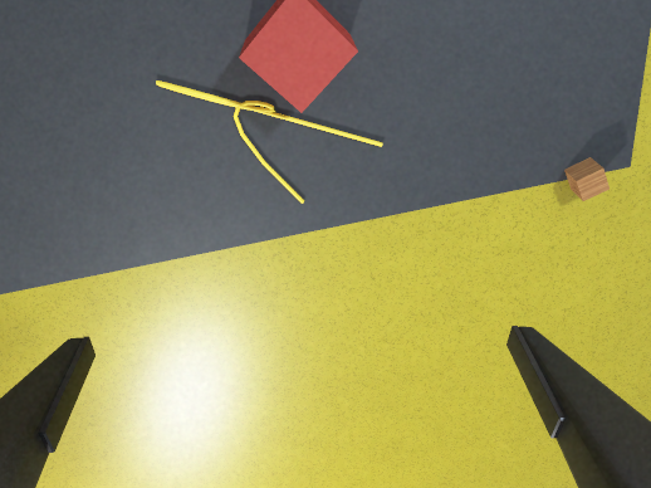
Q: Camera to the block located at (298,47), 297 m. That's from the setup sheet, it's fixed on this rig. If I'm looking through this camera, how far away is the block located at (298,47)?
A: That 297 m doesn't fit this picture. I'd estimate 297 millimeters.
